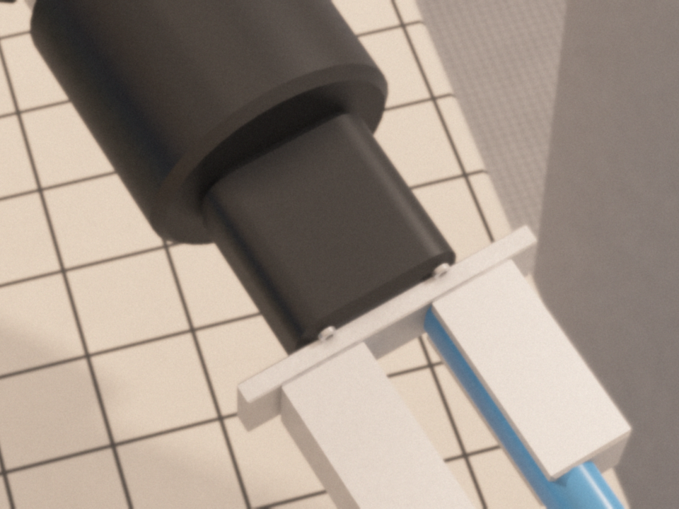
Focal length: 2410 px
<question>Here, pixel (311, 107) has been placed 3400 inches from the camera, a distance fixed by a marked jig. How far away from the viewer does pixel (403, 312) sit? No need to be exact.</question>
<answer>24 inches</answer>
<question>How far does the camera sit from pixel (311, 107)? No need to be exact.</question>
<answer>About 24 inches, going by the photo. Is 3400 inches a typo?</answer>
